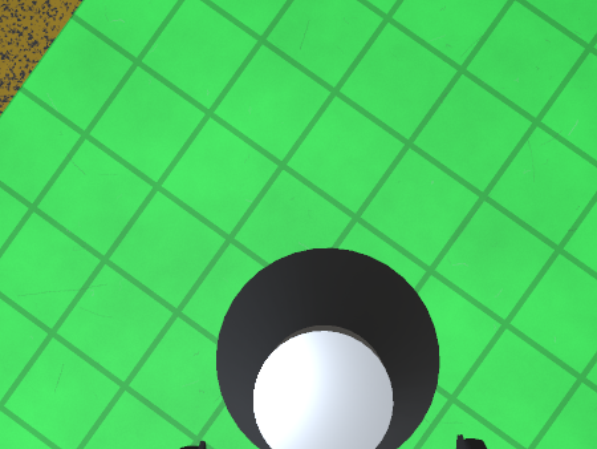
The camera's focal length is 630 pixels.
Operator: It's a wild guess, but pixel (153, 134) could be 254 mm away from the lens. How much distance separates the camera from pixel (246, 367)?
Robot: 171 mm
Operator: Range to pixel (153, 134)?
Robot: 339 mm
